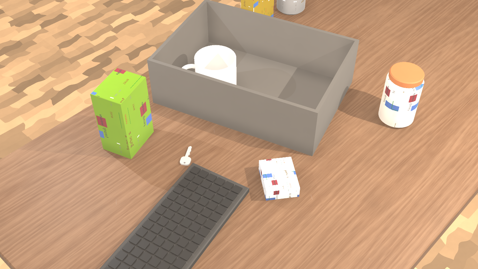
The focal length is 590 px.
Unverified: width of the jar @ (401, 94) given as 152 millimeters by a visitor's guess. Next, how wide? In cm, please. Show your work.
Depth ≈ 120.6 cm
Edge pixels: (383, 90), (419, 99)
Apparent span = √((419 - 383)² + (99 - 90)²) = 37 px
True span = depth × apparent span / focal length = 120.6 × 37 / 590 = 7.6 cm
